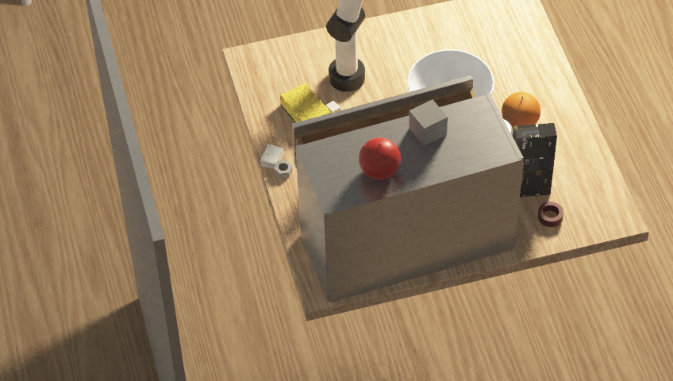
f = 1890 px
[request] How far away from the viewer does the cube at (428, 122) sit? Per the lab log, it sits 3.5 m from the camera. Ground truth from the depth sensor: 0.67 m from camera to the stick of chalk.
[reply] 3.5 m
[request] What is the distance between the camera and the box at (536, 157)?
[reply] approximately 3.71 m
